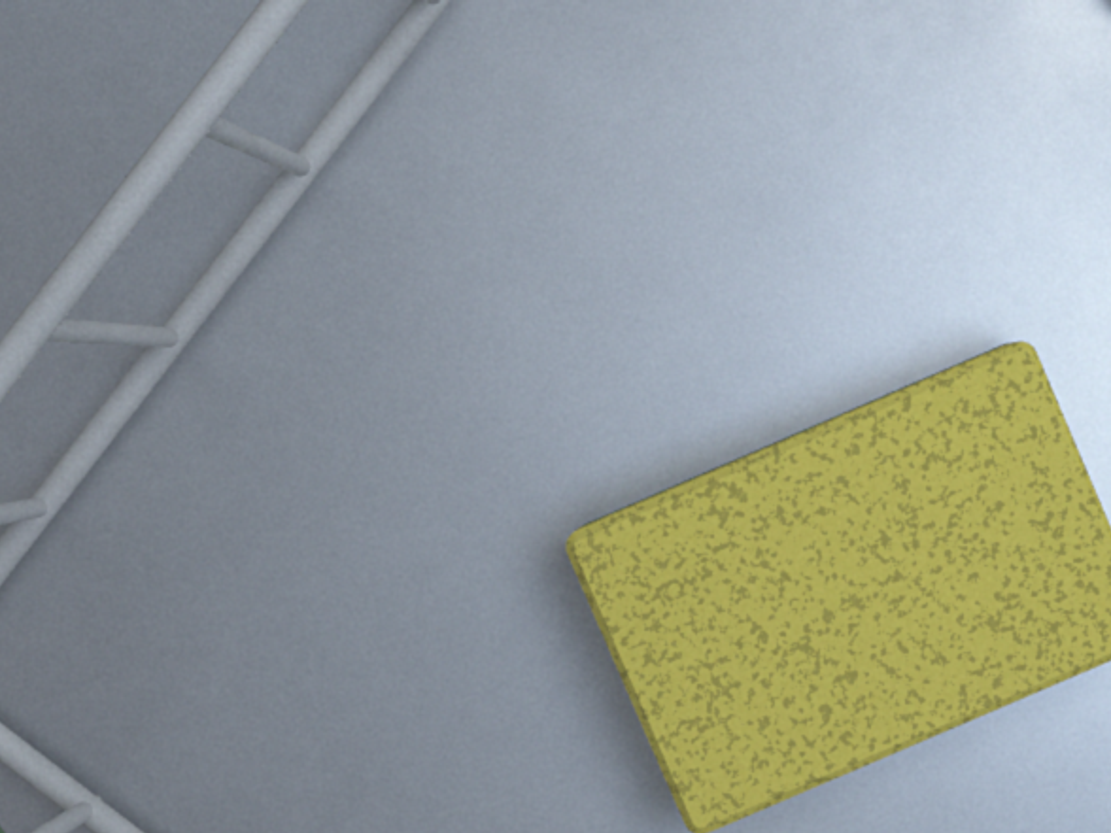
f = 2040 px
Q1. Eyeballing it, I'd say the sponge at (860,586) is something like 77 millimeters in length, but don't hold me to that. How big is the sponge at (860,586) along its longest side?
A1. The span of the sponge at (860,586) along its longest direction is 111 millimeters.

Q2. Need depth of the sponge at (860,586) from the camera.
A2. The sponge at (860,586) sits 447 millimeters from the camera.

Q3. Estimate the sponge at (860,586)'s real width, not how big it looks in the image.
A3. The sponge at (860,586) has a width of 73 millimeters.

